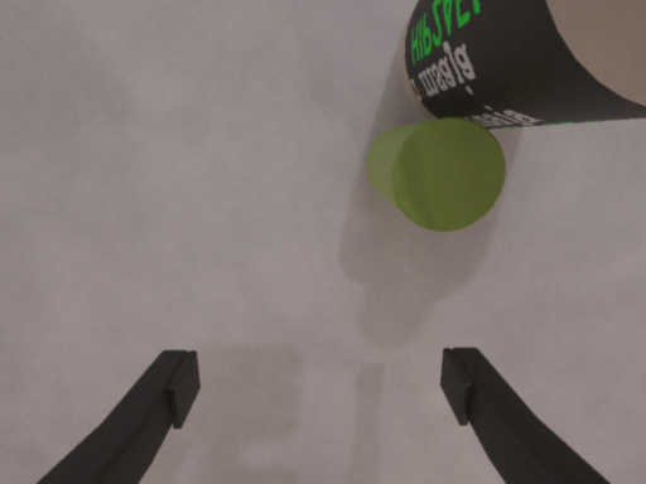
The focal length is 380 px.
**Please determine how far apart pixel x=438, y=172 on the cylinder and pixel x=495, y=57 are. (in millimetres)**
34 millimetres

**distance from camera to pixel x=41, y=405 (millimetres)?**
217 millimetres

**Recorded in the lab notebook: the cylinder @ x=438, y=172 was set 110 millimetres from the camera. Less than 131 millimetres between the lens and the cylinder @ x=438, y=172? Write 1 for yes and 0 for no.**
1

